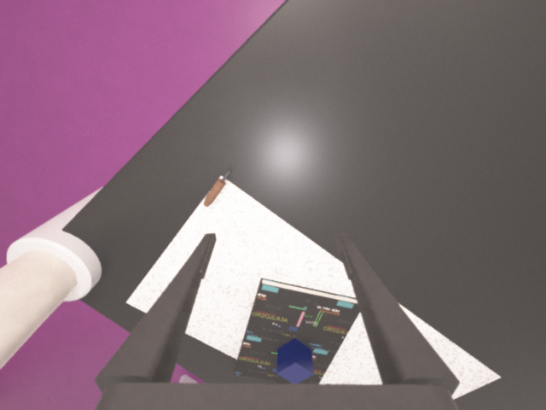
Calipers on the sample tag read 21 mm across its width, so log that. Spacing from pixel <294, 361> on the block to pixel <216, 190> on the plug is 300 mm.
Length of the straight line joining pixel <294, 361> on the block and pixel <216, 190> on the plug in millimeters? 300 mm.
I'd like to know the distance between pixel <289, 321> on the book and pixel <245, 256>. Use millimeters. 141 mm.
